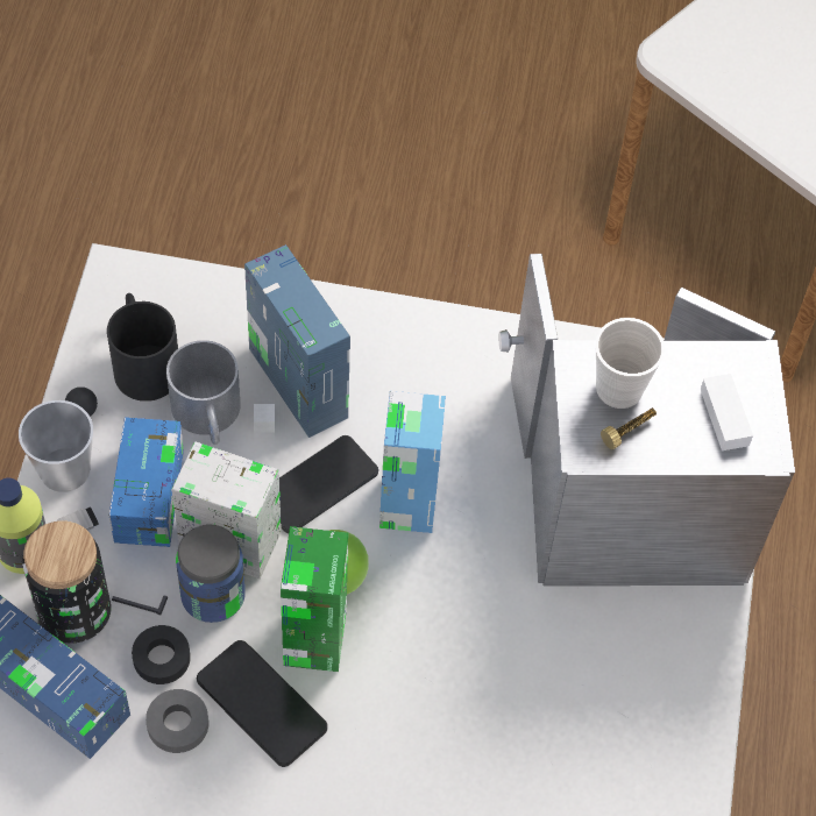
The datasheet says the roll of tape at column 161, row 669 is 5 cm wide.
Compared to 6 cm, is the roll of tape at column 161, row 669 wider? No
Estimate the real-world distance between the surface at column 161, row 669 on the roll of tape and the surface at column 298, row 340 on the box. Approx. 31 cm
